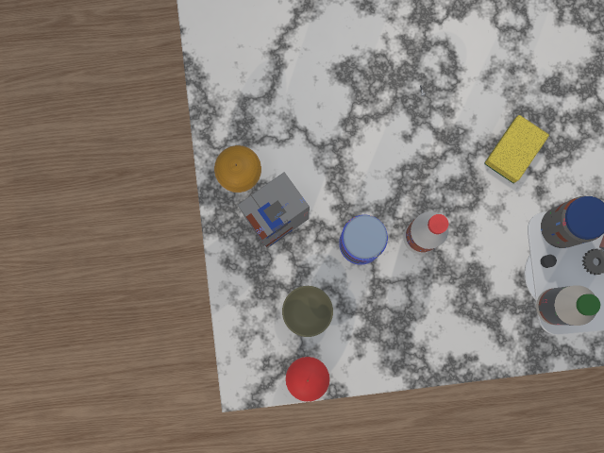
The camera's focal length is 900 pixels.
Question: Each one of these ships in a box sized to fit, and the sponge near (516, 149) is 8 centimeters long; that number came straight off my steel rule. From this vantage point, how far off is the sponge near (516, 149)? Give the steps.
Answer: Physical span = 8.0 cm (given)
Edges: (499, 174), (533, 124)
Apparent span = sqrt((533 - 499)^2 + (174 - 124)^2) = 60 px
Depth = focal length * physical span / apparent span = 900 * 8.0 / 60 = 120.0 cm
